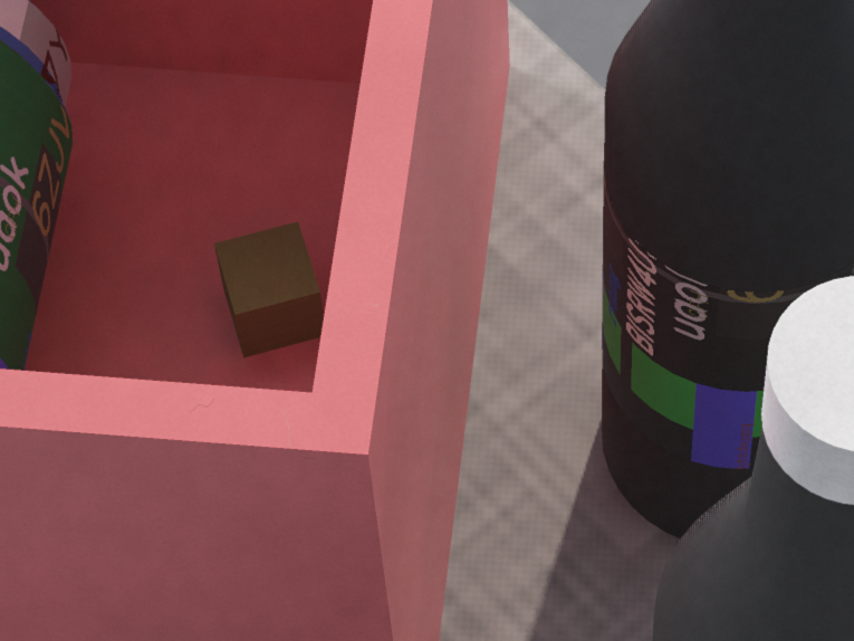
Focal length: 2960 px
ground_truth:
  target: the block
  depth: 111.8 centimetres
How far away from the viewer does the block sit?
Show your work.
Depth = 111.8 cm (given)
So the depth is 111.8 cm.
